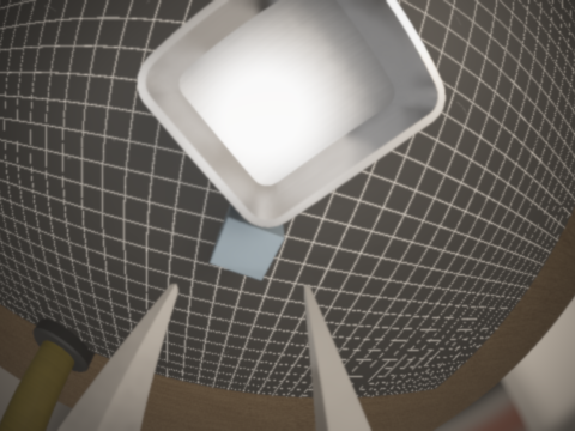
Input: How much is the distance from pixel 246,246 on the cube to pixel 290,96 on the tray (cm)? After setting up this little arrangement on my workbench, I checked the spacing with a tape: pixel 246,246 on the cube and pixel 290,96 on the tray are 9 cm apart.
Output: 9 cm
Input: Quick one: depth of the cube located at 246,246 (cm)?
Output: roughly 15 cm
